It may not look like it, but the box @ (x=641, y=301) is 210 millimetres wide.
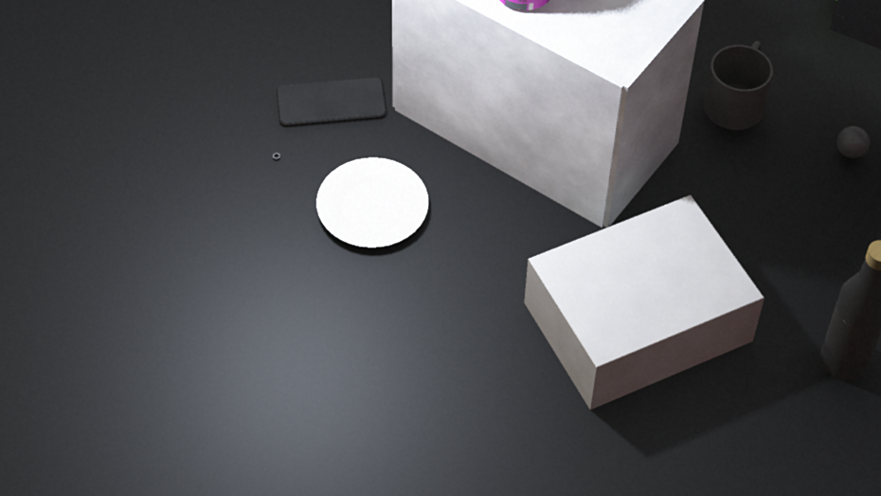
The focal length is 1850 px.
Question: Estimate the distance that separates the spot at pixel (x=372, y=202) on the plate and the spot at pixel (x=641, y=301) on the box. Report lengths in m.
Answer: 0.34m.

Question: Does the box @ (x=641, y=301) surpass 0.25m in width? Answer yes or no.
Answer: No.

